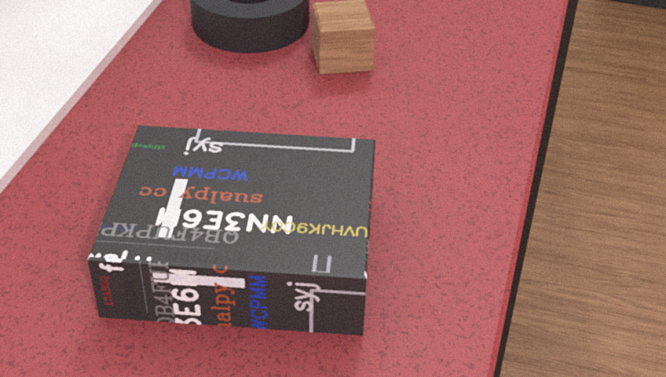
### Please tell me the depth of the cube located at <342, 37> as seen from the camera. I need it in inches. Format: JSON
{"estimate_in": 16.9}

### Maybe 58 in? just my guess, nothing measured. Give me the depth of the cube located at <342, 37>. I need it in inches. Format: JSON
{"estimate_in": 16.9}

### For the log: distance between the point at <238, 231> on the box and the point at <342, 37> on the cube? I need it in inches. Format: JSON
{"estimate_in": 5.5}

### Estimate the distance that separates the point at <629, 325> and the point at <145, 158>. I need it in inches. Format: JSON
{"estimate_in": 53.6}

